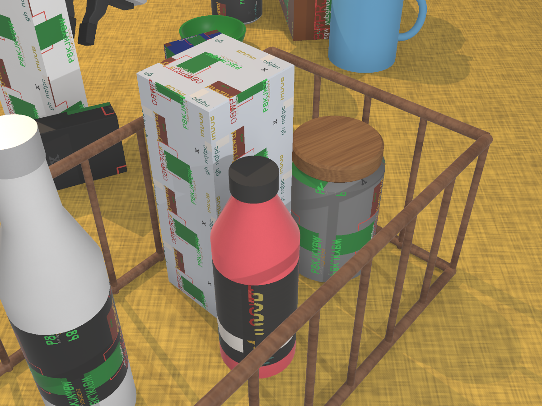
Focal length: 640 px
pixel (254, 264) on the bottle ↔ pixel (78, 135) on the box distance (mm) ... 294
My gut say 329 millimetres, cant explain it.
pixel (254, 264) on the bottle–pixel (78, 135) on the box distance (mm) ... 294
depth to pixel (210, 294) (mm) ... 494
